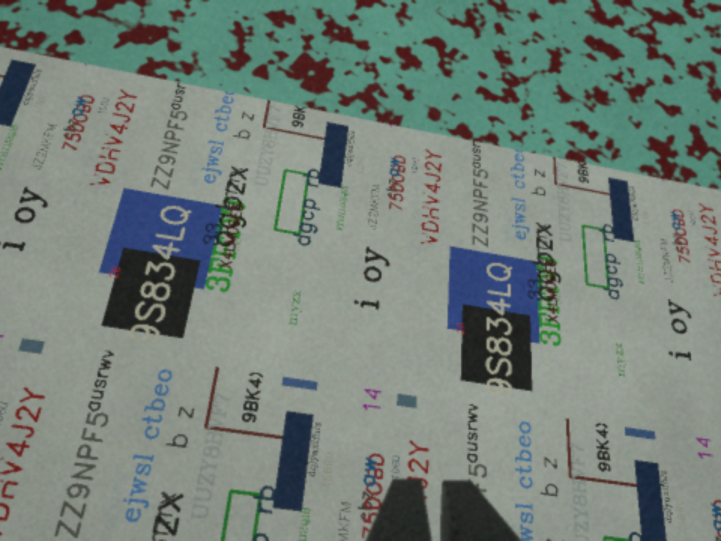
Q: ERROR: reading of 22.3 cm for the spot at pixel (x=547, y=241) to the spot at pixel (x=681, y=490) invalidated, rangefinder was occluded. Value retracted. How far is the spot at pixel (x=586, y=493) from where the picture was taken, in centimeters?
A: 24 cm.
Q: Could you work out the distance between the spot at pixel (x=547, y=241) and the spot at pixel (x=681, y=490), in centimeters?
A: 9.8 cm.
